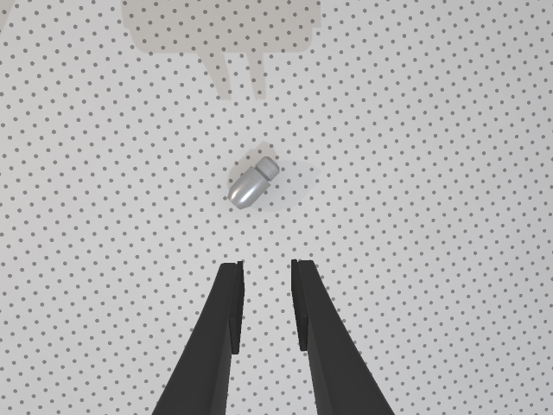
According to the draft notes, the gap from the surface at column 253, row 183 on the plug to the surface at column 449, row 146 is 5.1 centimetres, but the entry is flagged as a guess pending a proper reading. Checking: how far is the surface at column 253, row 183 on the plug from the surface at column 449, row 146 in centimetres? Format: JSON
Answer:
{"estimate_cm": 16.4}
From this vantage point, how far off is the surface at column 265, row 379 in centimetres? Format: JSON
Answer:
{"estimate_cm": 22.2}
